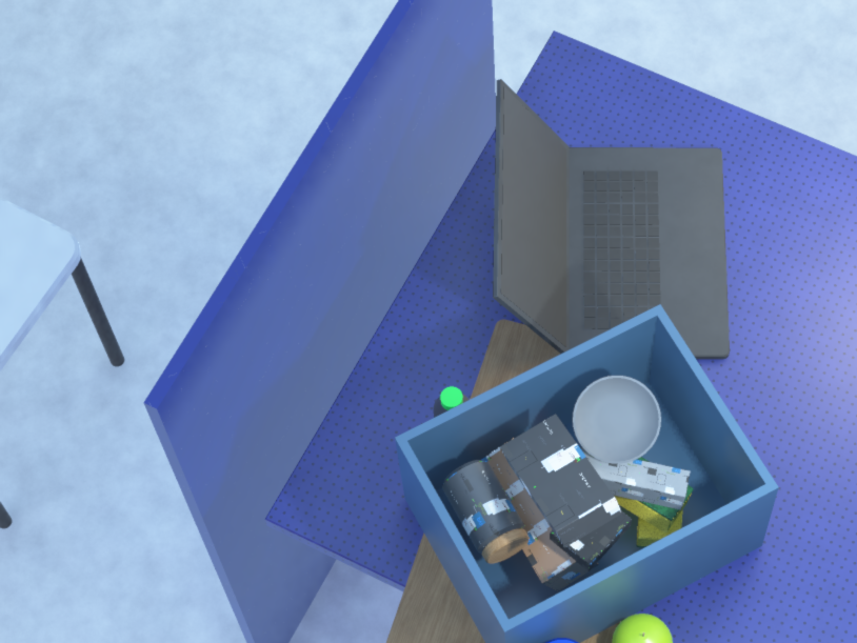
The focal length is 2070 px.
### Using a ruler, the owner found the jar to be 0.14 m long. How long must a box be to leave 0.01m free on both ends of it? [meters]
0.16m

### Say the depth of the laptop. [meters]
3.12m

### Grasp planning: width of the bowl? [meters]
0.12m

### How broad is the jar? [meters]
0.07m

